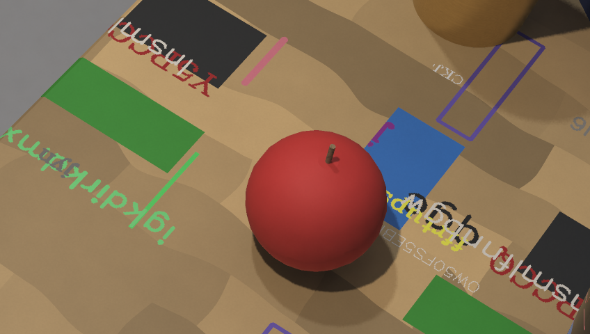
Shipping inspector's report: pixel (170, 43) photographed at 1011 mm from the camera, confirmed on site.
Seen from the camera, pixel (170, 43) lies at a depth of 1011 mm.
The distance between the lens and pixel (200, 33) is 1018 mm.
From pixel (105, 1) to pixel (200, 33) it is 1029 mm.
